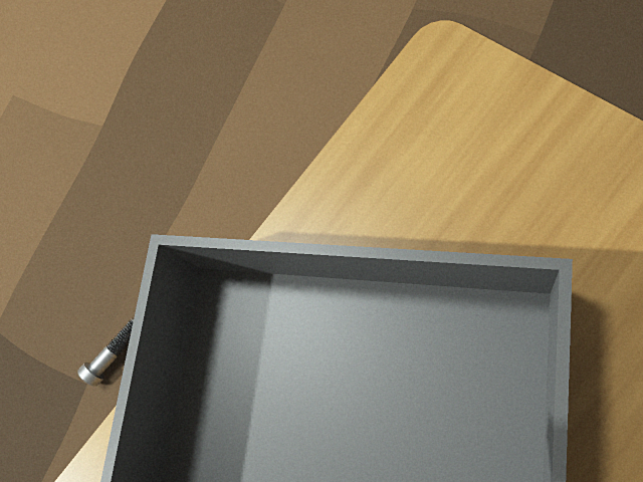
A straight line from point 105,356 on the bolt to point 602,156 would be 19.3 centimetres long.
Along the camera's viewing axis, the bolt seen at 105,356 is 24.2 centimetres out.
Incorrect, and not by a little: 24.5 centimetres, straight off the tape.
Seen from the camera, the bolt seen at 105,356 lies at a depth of 24.5 centimetres.
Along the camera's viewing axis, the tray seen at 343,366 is 22.4 centimetres out.
